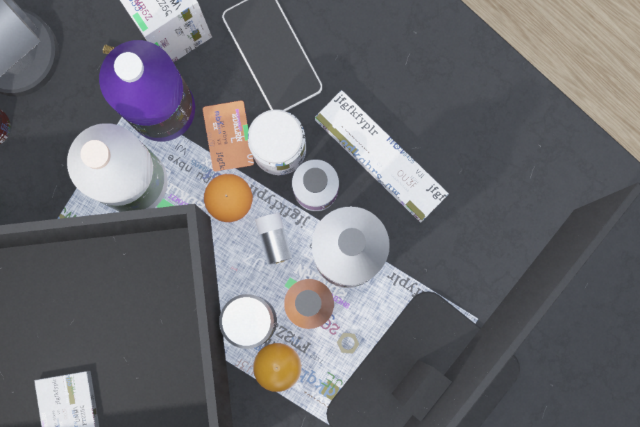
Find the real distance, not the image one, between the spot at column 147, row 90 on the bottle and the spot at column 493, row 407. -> roughly 0.61m
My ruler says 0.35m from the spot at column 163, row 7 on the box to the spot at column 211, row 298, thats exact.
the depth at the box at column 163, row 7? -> roughly 1.64m
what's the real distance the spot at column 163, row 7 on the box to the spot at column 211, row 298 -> 0.35m
